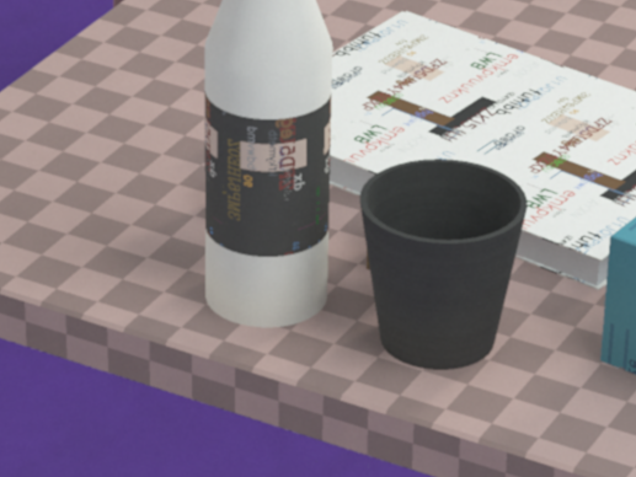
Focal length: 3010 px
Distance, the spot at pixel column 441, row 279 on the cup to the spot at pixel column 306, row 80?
0.4 ft.

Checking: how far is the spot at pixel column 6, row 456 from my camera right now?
9.6 ft.

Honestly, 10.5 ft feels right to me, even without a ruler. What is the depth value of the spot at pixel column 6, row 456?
9.6 ft.

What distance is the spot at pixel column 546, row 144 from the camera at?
5.2 ft.

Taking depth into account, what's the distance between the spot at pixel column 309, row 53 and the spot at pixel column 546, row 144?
0.8 ft.

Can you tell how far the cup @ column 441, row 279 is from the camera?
4.6 ft.

